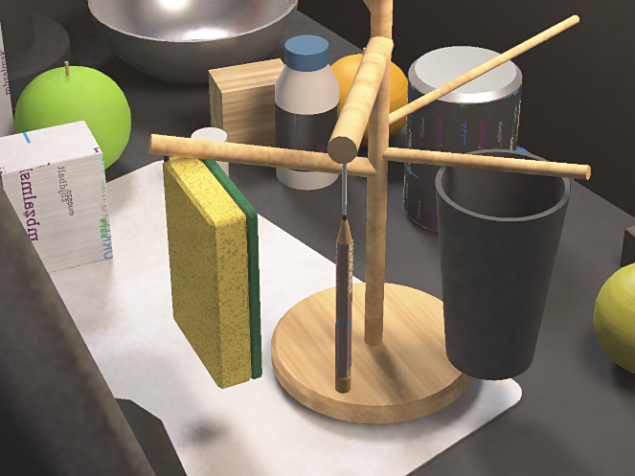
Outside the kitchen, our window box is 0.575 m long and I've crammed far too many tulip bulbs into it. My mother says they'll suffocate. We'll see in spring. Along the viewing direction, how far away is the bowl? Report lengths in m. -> about 1.227 m
